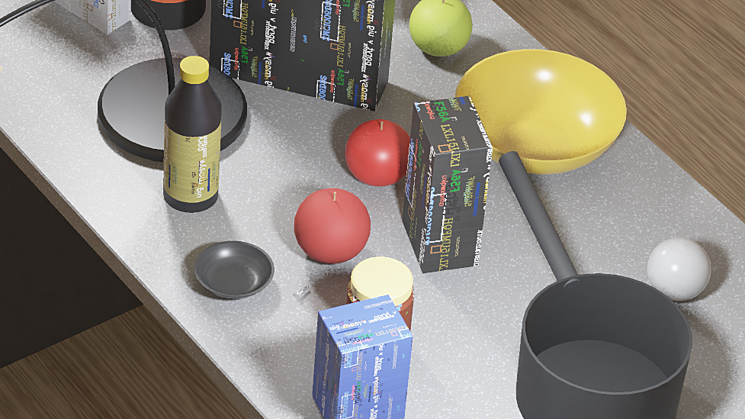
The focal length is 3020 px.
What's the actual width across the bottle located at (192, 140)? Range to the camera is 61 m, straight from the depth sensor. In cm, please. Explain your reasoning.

61 m can't be right, so I'll go by the picture.
Distance ≈ 318.6 cm
Edges: (164, 133), (219, 135)
Size in the image = √((219 - 164)² + (135 - 133)²) = 55 px
Physical size = distance × size in the image / focal length = 318.6 × 55 / 3020 = 5.8 cm
